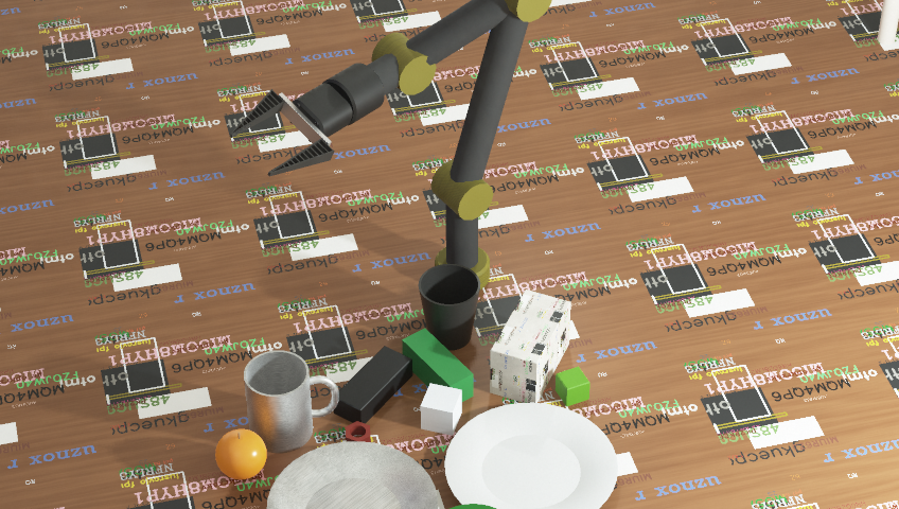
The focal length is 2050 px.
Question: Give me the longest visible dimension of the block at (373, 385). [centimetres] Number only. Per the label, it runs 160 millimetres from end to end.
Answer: 16

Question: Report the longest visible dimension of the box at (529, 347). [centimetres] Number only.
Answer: 20

